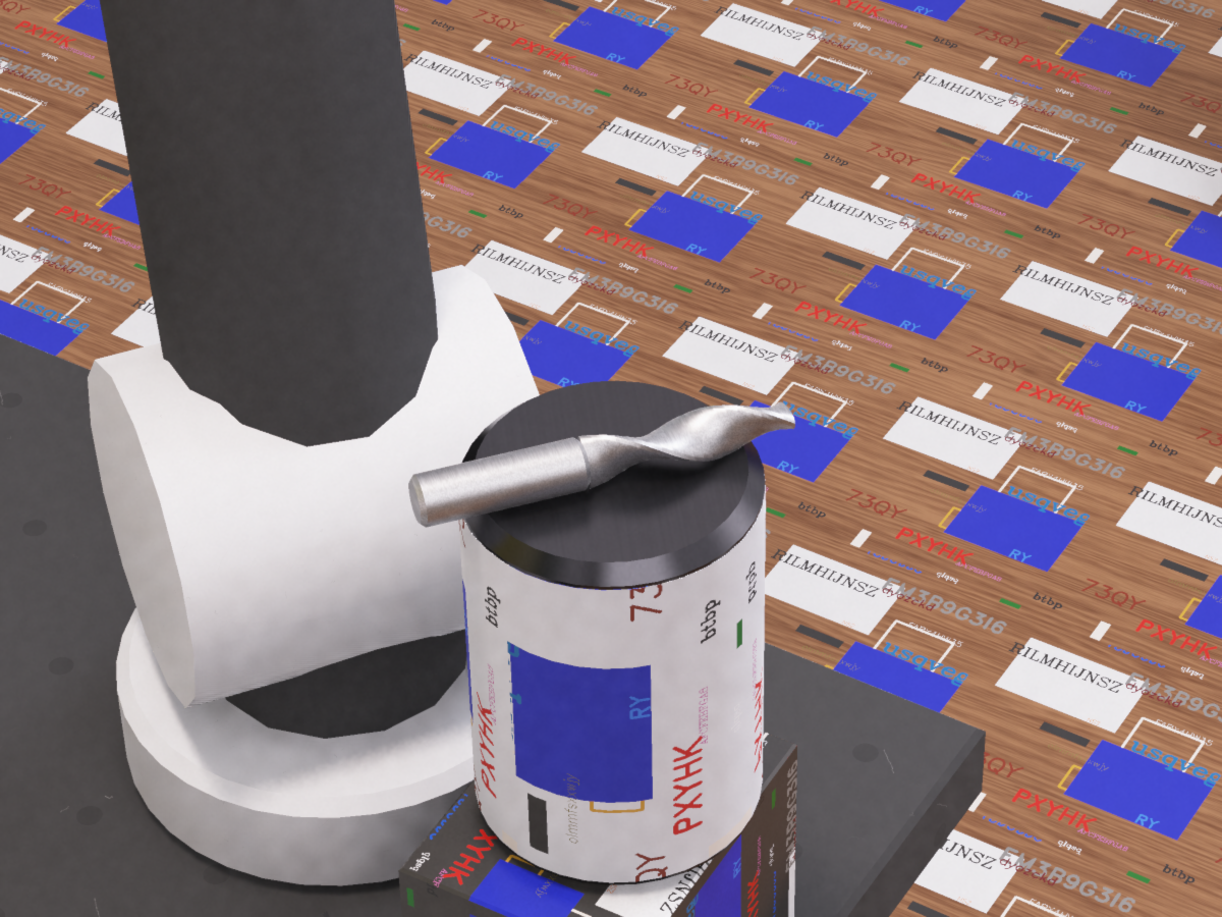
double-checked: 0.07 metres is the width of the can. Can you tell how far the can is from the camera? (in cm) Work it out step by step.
Physical size = 7.0 cm (given)
Opposite edges: (469, 676), (762, 658)
Apparent size = √((762 − 469)² + (676 − 658)²) = 294 px
Focal length ≈ 3820 px
Distance from the camera = focal length × physical size ÷ apparent size = 3820 × 7.0 ÷ 294 = 91.0 cm
